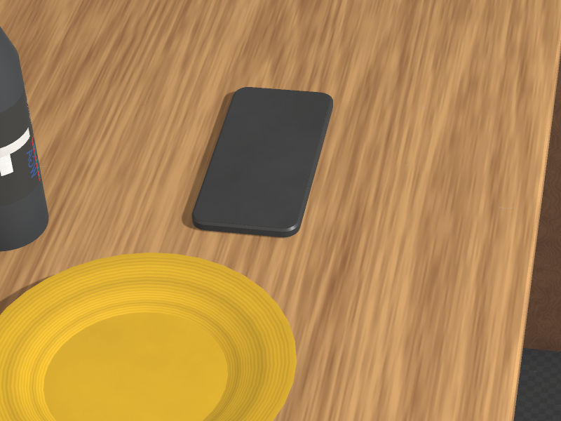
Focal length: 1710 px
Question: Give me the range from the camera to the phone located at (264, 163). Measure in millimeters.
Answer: 1217 mm

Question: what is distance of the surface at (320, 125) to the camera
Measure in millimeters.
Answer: 1246 mm

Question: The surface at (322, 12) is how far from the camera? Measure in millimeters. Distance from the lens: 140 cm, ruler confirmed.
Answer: 1400 mm

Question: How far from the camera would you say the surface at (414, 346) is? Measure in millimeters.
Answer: 1108 mm

